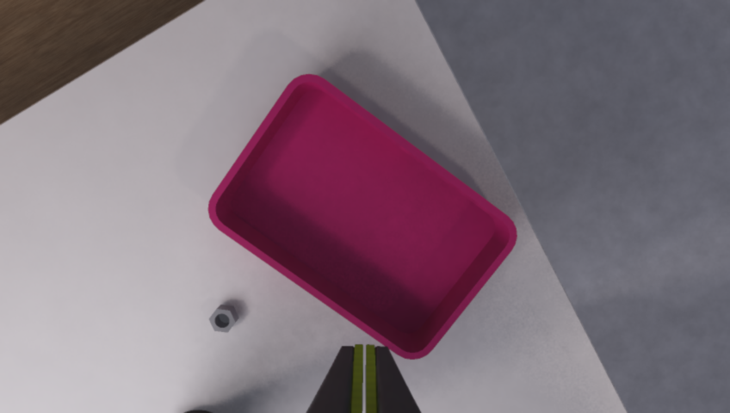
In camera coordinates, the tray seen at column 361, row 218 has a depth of 444 mm.
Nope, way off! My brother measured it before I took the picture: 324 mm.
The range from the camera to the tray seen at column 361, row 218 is 324 mm.
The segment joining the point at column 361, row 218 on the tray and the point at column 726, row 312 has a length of 862 mm.
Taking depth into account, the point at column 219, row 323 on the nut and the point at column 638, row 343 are 819 mm apart.
